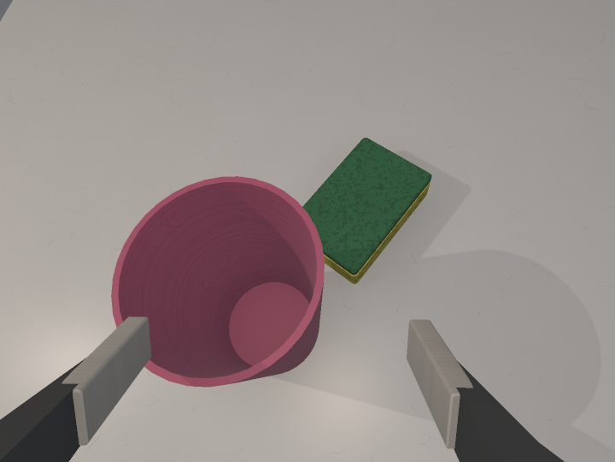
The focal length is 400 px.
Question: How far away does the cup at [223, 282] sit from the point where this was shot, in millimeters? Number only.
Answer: 249

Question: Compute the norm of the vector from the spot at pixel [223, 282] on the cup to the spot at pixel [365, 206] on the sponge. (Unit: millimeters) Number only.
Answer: 103

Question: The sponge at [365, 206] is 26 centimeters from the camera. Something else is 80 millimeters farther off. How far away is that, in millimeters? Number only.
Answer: 340

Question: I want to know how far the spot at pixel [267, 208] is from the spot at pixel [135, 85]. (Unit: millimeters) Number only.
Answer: 256

